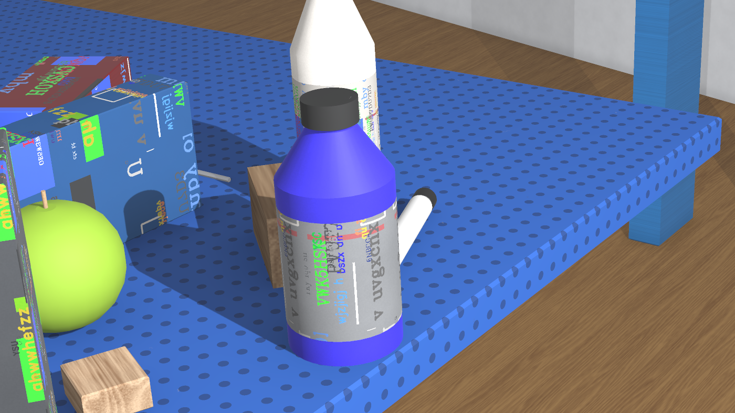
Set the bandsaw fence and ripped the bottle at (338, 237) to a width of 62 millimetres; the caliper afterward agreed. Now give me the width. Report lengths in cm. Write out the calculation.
Real size ≈ 6.2 cm (your figure)
No estimate is needed, so the answer is 6.2 cm.
